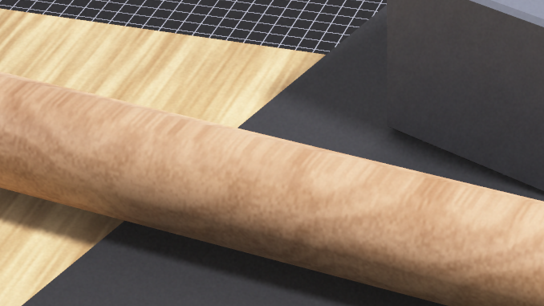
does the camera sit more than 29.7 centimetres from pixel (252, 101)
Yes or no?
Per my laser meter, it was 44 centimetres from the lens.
Yes.
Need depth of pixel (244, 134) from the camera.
About 38.1 centimetres.
